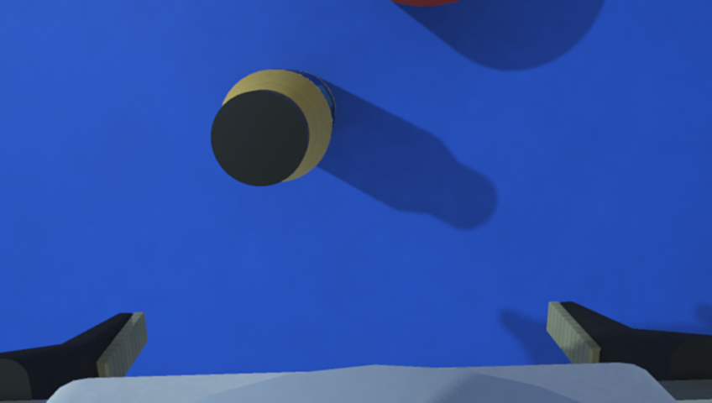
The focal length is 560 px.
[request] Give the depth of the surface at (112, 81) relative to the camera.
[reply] 30.1 cm
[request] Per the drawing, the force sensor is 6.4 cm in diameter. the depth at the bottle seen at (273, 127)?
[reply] 17.4 cm
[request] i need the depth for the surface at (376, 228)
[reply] 32.2 cm
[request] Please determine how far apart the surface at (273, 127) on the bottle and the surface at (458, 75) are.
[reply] 15.9 cm
